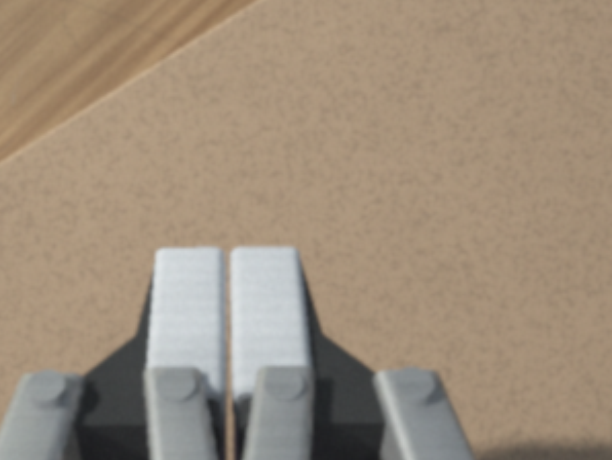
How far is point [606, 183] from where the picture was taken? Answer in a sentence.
It's 177 mm away.
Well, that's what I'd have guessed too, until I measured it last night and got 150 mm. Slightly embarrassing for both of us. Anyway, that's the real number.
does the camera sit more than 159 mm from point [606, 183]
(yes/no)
No
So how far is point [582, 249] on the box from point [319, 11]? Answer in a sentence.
I get 59 mm.
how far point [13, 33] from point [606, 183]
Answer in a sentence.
It comes to 109 mm.
